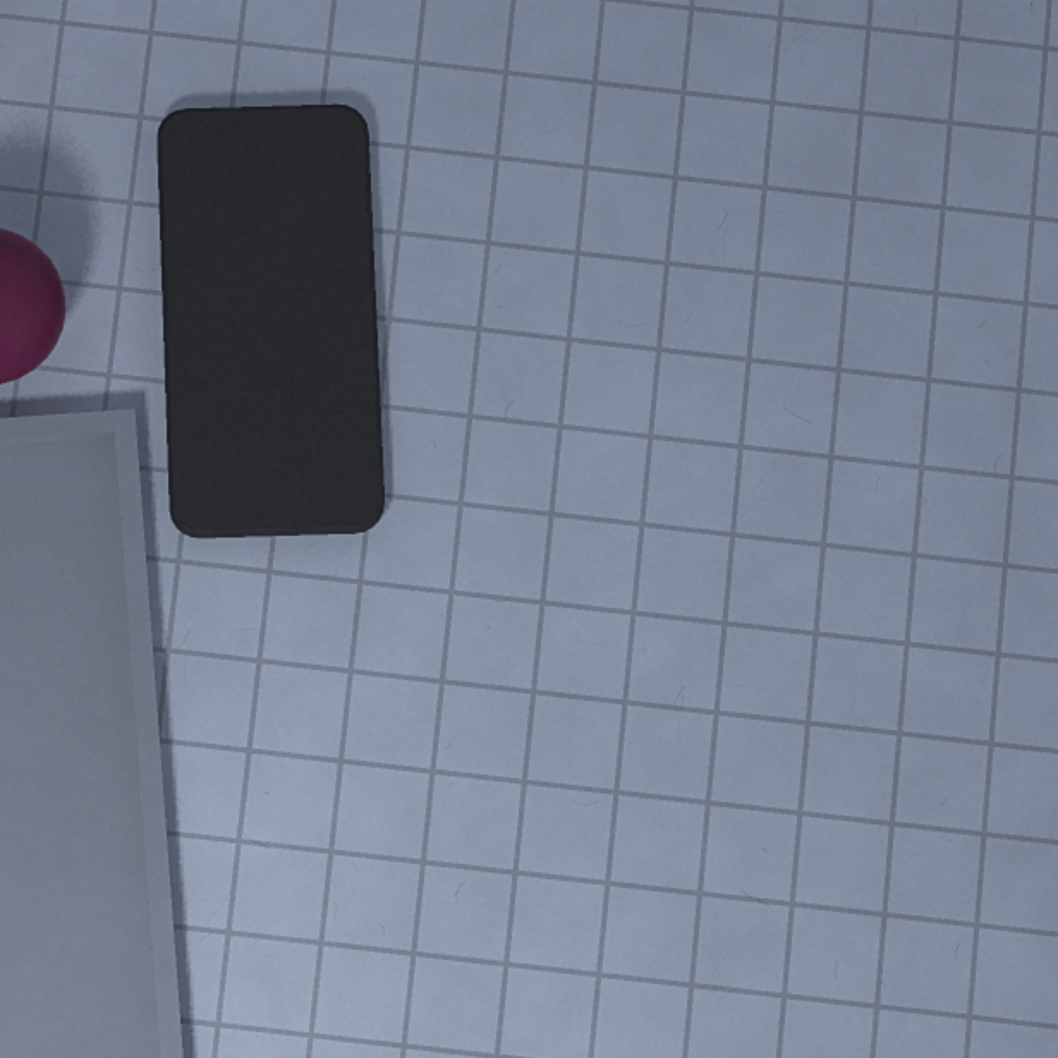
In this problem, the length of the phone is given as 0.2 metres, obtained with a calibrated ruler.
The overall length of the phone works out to 0.2 metres.
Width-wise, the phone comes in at 0.1 metres.
